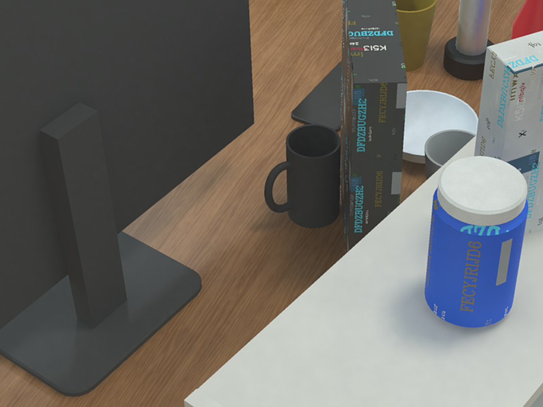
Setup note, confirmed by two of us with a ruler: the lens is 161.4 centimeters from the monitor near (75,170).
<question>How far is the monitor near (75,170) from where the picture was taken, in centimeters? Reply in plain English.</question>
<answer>Along the camera's viewing axis, the monitor near (75,170) is 161.4 centimeters out.</answer>
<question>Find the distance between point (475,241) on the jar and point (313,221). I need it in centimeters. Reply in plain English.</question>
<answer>Between point (475,241) on the jar and point (313,221), the distance is 81.7 centimeters.</answer>
